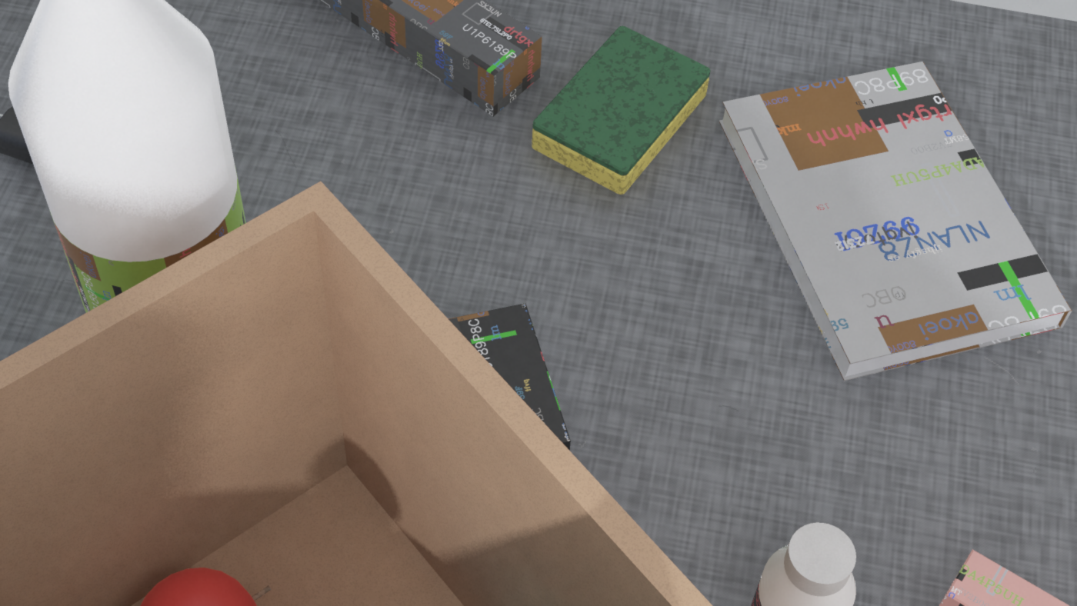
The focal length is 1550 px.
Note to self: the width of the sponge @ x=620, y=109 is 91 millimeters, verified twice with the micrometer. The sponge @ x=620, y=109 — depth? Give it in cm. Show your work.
Real size ≈ 9.1 cm, as given
Edges: (577, 72), (664, 144)
Size in the image = sqrt((664 - 577)^2 + (144 - 72)^2) = 113 px
Distance from the camera = focal length * real size / size in the image = 1550 * 9.1 / 113 = 124.8 cm
